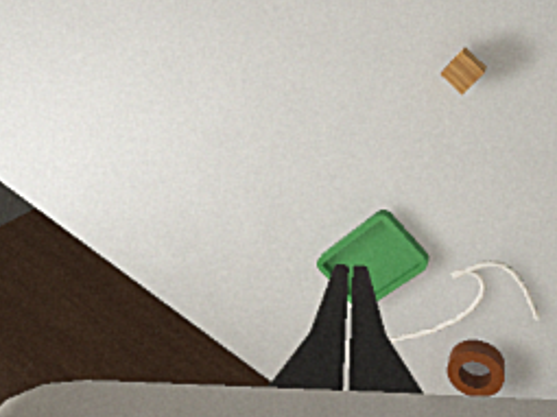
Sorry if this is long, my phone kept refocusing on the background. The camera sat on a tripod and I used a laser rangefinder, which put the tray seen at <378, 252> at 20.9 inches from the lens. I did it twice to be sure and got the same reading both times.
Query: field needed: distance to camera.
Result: 20.9 inches
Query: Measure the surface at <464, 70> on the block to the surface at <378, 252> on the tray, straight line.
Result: Around 7.9 inches
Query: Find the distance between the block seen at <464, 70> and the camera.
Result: Around 16 inches
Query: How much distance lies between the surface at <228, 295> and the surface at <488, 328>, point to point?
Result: Around 11.2 inches
